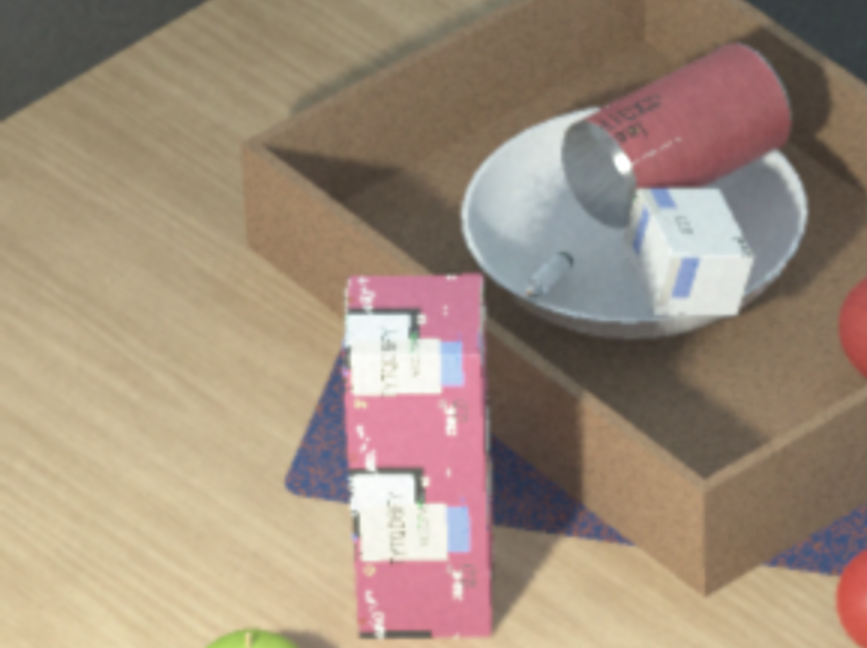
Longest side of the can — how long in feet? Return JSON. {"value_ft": 0.4}
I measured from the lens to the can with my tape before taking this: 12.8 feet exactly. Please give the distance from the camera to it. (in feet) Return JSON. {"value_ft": 12.8}
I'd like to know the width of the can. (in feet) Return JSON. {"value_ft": 0.2}
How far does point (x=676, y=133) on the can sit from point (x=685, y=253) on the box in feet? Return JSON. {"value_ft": 0.3}
